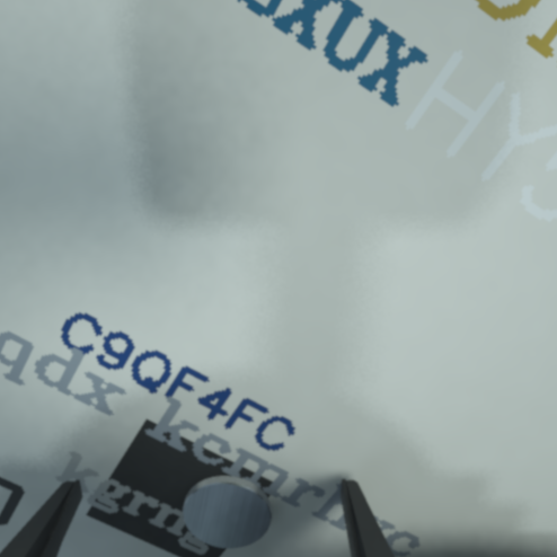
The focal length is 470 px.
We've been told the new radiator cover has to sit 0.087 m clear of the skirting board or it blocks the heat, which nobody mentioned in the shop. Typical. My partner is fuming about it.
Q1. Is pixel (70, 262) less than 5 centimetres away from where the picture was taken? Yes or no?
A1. No.

